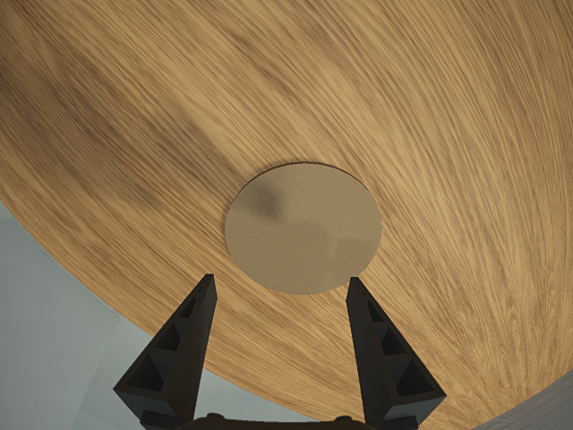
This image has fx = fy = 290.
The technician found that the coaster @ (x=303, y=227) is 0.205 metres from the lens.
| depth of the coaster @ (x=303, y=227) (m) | 0.205 |
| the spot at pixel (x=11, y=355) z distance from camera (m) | 0.809 |
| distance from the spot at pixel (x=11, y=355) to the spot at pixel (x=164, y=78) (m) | 1.618 |
